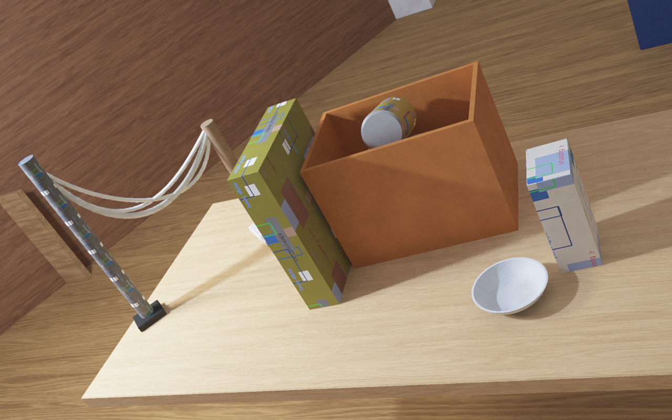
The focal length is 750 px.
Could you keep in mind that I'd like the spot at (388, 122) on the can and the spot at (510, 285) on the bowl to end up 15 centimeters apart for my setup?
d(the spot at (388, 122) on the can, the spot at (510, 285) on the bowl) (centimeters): 32.3
